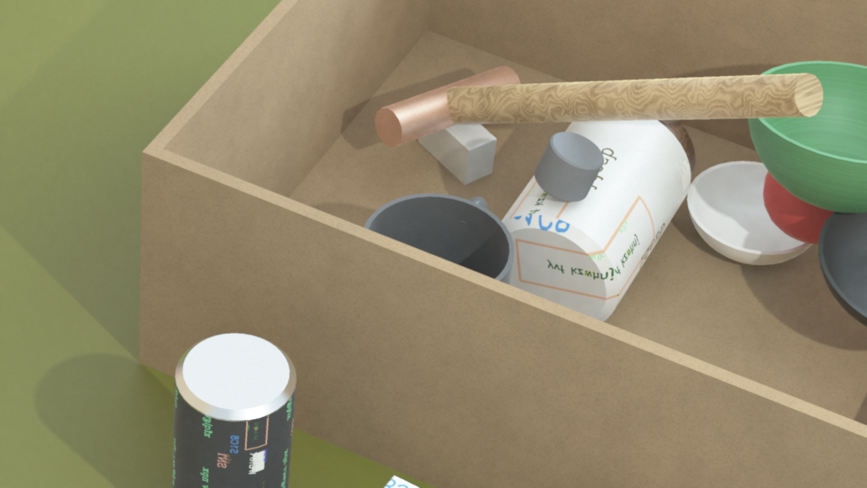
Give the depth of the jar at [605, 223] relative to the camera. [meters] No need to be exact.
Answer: 1.5 m
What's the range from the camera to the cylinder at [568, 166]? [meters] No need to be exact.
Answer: 1.5 m
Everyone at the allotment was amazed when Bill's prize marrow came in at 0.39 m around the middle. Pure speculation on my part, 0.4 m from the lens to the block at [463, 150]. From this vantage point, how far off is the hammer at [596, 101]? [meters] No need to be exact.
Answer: 1.5 m
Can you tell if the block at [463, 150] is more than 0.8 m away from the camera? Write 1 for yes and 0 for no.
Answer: 1
